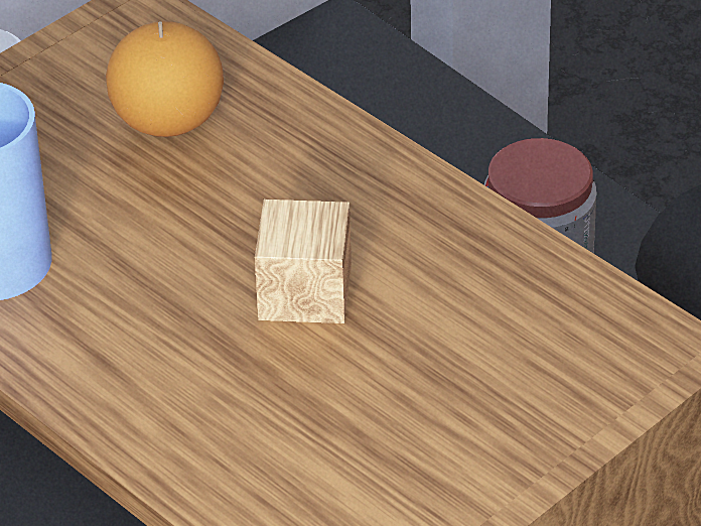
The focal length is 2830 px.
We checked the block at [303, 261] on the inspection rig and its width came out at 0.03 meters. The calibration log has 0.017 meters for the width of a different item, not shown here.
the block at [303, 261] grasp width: 0.03 meters
